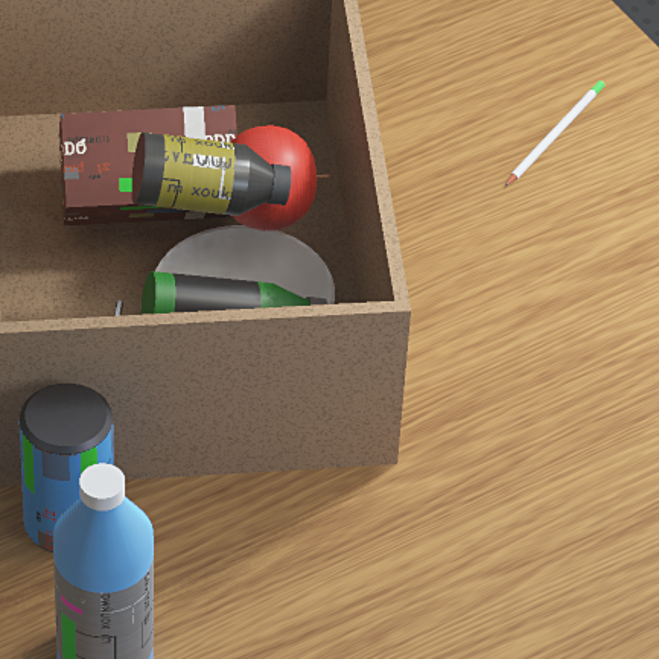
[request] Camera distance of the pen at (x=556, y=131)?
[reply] 2.65 metres
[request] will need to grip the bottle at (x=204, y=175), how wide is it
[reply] 0.05 metres
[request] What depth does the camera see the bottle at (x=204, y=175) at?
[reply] 2.39 metres
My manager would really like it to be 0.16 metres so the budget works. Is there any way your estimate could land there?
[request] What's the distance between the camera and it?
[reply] 2.39 metres
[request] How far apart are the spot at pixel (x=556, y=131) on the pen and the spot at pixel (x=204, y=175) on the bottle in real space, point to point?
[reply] 0.39 metres
